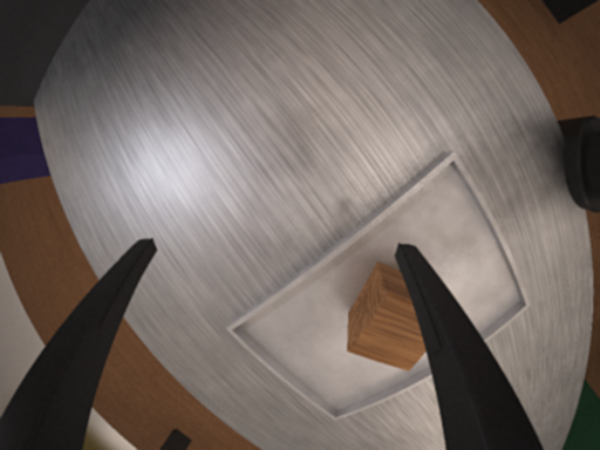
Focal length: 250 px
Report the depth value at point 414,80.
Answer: 14.2 centimeters
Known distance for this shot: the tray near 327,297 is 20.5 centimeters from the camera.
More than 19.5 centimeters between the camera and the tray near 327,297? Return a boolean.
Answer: true
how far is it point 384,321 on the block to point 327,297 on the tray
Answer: 6.9 centimeters
